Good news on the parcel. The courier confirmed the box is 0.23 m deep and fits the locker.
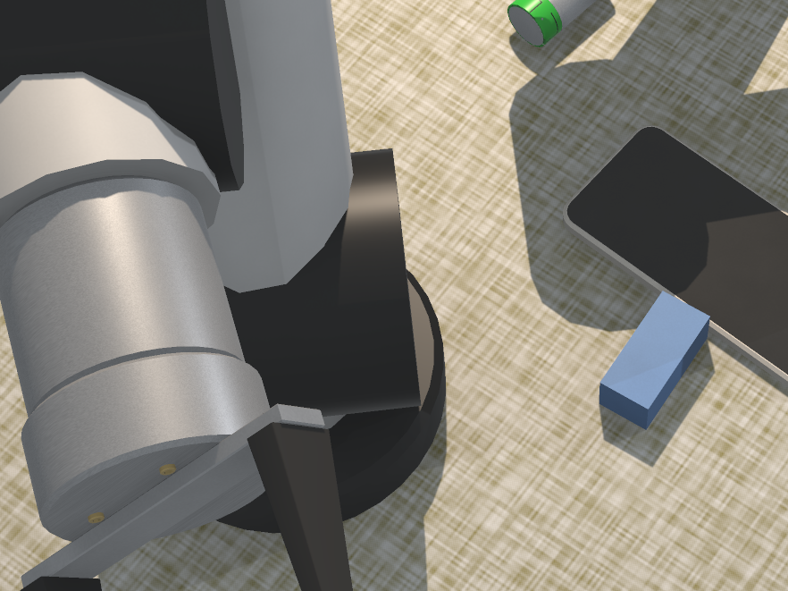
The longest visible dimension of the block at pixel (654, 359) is 0.059 m.
